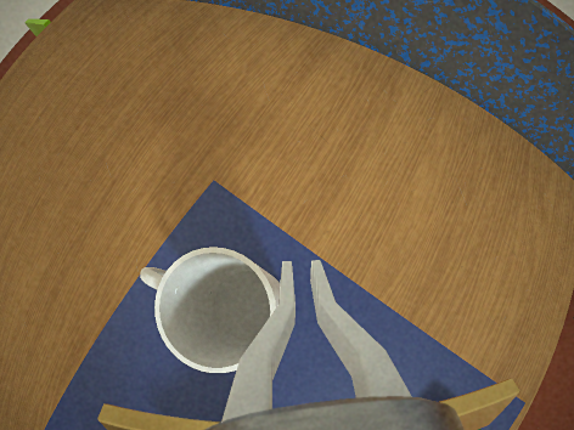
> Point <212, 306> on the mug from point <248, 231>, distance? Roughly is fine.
Roughly 8 centimeters.
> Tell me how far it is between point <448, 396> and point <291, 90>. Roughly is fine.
36 centimeters
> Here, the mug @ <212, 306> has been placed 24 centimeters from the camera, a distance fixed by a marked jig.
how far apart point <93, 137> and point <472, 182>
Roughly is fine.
Straight line: 47 centimeters.
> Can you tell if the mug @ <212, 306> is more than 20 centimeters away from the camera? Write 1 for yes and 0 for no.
1
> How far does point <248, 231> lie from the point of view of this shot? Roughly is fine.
27 centimeters.
